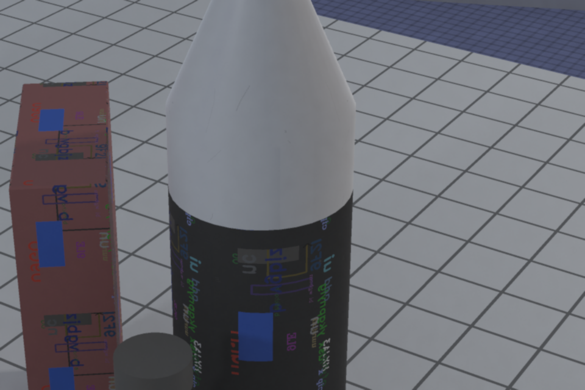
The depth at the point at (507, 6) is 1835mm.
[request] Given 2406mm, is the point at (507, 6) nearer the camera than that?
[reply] Yep
